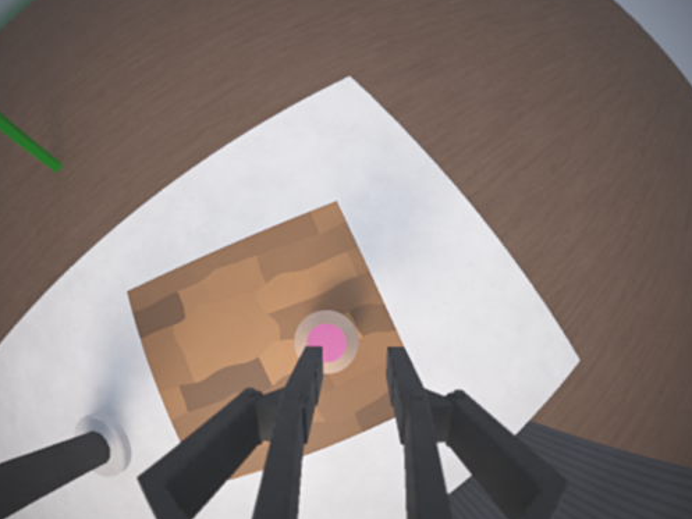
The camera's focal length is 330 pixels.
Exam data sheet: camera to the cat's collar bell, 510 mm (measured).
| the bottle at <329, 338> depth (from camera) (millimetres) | 248 |
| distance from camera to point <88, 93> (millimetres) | 1301 |
